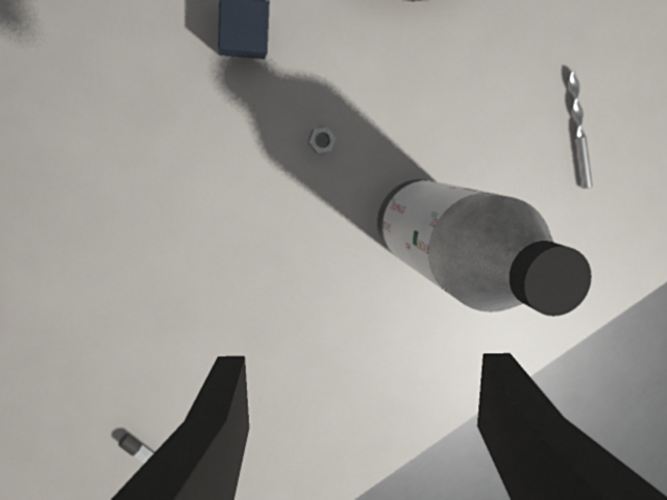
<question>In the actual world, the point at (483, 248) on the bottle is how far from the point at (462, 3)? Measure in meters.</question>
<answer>Just about 0.205m.</answer>
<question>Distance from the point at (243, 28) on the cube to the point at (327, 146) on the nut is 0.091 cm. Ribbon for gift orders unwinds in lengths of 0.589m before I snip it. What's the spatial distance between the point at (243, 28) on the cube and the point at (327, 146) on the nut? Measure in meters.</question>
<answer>That 0.091 cm doesn't fit this picture. I'd estimate 0.091m.</answer>
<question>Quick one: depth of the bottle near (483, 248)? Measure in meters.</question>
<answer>Maybe 0.254m.</answer>
